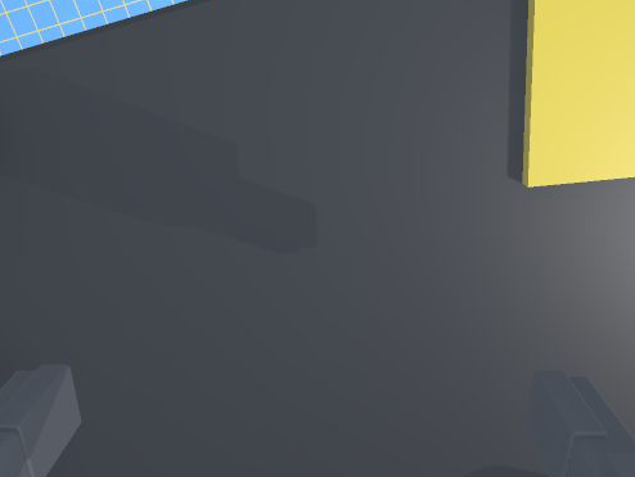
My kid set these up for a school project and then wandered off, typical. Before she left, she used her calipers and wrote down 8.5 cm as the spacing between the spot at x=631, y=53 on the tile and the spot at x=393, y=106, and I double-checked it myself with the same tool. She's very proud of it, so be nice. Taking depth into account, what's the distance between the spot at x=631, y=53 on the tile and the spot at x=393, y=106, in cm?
8.5

